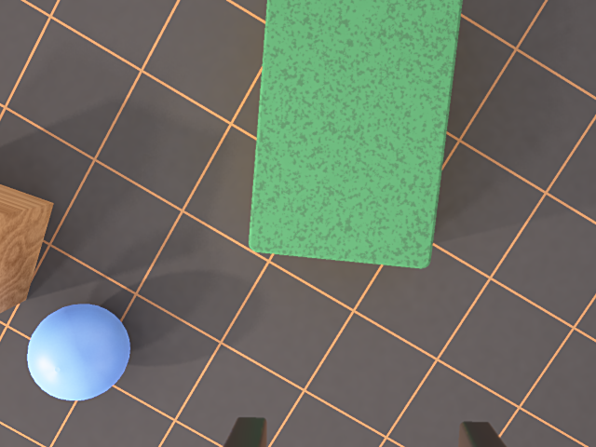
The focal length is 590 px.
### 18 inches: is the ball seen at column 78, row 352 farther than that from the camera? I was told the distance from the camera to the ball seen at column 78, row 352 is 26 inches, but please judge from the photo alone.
No.

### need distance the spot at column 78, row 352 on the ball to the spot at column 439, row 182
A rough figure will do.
Approx. 6 inches.

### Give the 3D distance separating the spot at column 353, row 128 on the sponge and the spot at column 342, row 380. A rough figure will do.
Approx. 5 inches.

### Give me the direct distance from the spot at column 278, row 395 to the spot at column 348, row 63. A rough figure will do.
Approx. 6 inches.

